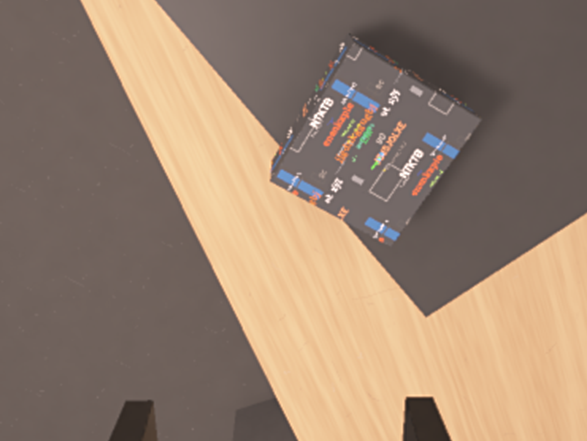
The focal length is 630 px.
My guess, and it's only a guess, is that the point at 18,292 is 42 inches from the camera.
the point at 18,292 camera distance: 58.1 inches
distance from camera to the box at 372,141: 14.4 inches
